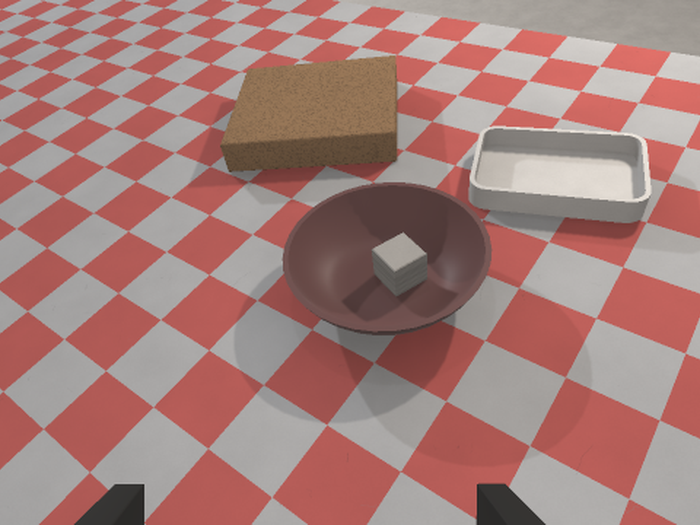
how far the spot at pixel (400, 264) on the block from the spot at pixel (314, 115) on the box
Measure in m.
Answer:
about 0.158 m
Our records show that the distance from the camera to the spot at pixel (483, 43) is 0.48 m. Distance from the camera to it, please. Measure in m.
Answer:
0.48 m
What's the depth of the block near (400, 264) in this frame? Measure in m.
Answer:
about 0.282 m
